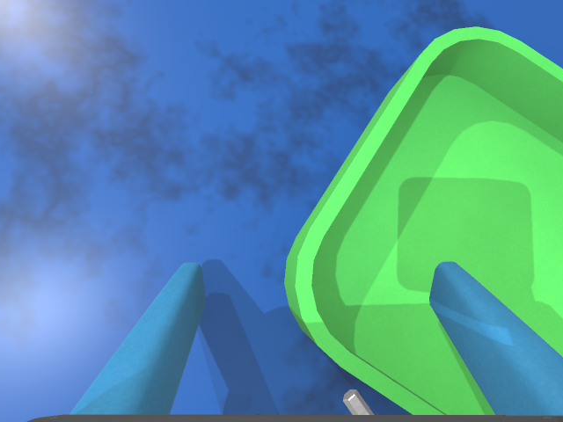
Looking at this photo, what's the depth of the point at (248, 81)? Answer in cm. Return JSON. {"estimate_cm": 12.5}
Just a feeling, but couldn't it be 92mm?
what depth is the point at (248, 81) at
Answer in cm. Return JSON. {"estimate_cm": 12.5}
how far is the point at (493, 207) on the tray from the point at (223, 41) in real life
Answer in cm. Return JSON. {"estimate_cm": 11.7}
